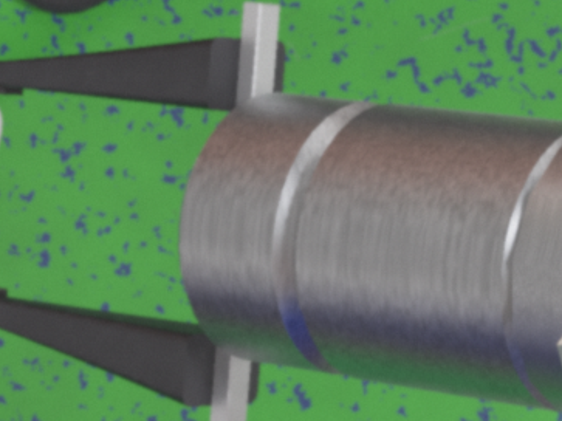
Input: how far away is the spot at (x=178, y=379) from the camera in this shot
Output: Roughly 0.917 m.
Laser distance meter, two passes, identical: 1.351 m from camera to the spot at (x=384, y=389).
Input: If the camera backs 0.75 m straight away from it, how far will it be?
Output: Going by the figure you gave, it's 2.101 m.
